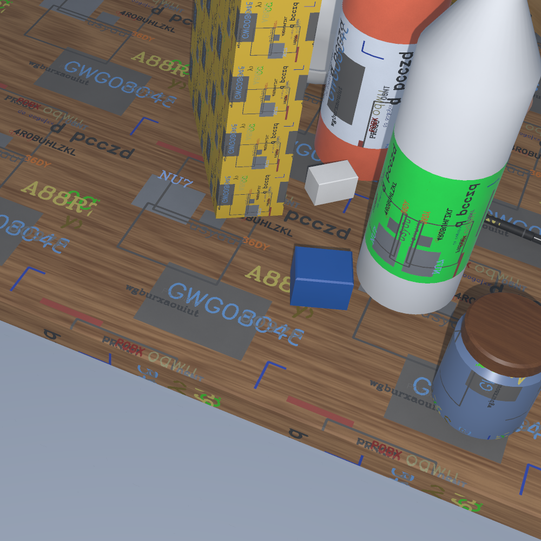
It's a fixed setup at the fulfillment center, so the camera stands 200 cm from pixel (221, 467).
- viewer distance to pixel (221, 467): 200 cm
